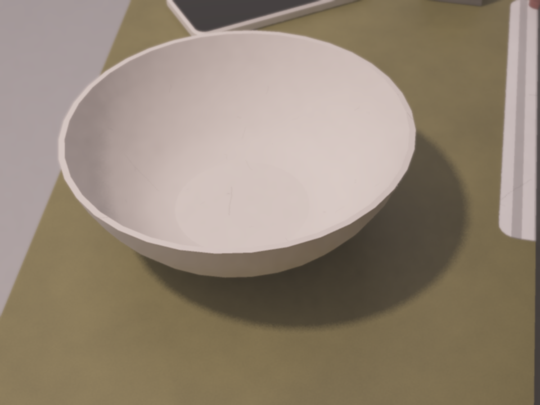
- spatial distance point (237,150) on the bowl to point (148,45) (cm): 13.9
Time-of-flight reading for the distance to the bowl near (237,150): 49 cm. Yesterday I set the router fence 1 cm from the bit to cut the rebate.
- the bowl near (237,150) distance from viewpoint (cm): 49
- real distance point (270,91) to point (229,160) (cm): 4.7
